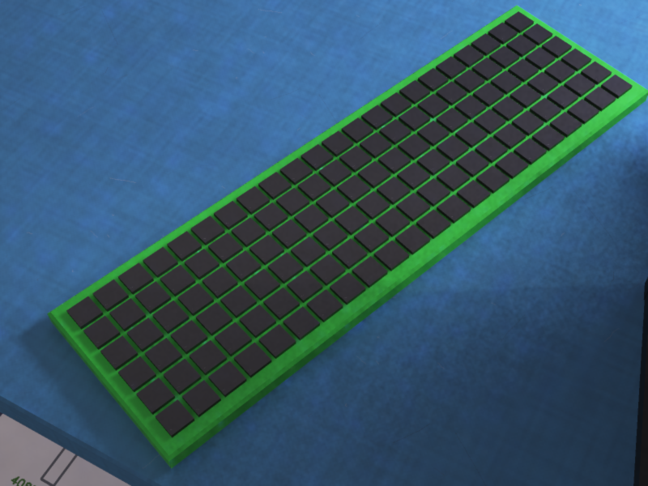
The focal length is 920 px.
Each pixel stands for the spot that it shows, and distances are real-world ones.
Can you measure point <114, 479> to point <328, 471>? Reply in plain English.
Roughly 33.3 inches.
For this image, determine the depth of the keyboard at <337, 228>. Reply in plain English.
23.8 inches, roughly.
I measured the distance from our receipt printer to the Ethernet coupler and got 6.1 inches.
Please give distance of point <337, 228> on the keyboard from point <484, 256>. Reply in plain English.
Somewhere around 3.9 inches.
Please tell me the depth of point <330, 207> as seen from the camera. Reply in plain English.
24.2 inches, roughly.
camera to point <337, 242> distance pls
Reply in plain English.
I'd say 23.6 inches.
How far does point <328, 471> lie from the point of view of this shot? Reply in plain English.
I'd estimate 20.7 inches.
